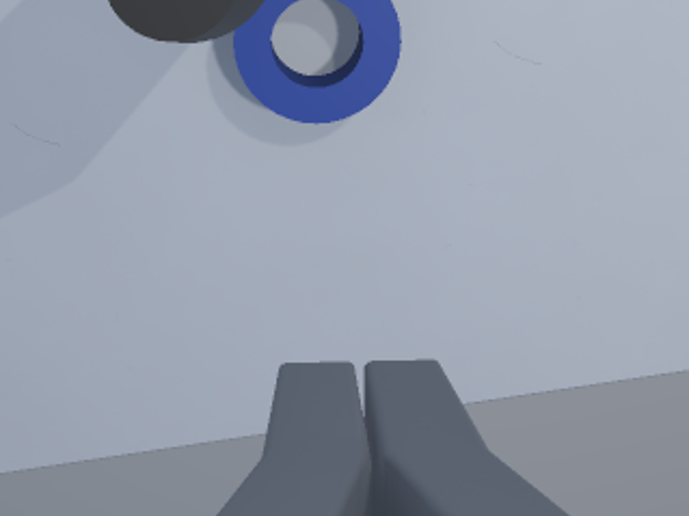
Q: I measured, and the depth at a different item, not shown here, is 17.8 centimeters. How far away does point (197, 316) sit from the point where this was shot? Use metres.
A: 0.428 m
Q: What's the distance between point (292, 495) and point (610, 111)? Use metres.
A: 0.338 m
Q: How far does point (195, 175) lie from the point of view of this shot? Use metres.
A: 0.406 m
